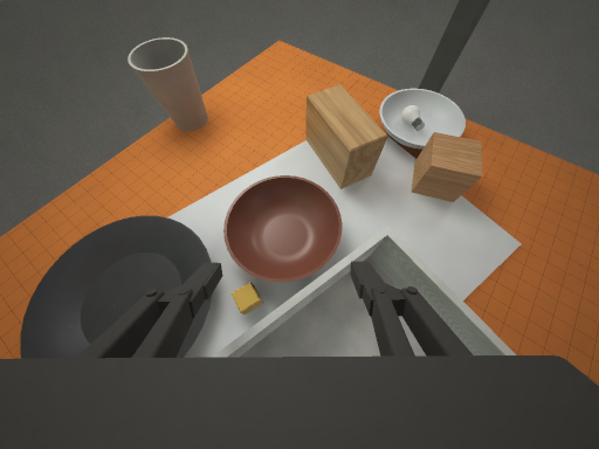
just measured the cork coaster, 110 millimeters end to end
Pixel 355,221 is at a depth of 267 millimeters.
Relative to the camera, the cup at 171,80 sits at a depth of 264 millimeters.
